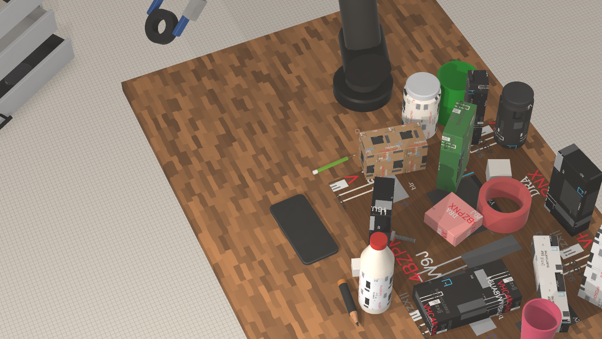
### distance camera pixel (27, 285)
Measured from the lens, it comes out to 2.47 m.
2.47 m

